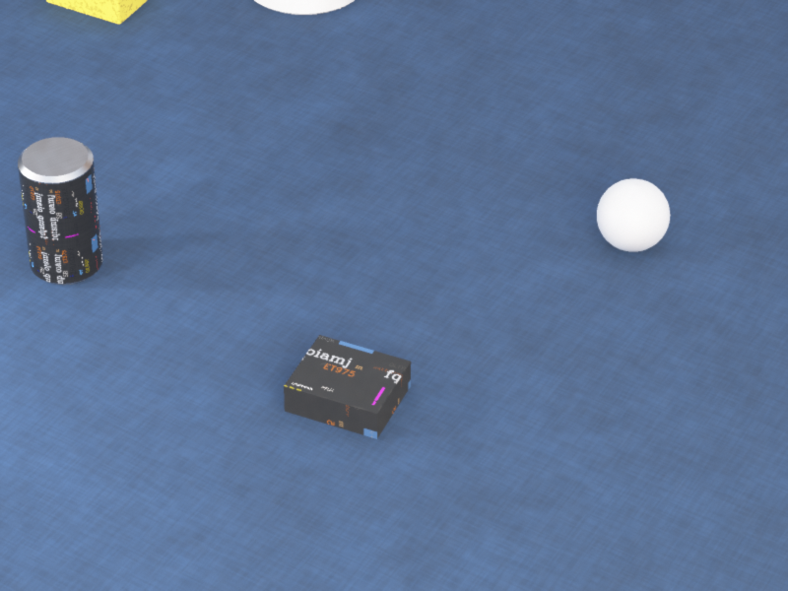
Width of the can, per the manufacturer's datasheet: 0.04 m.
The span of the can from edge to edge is 0.04 m.
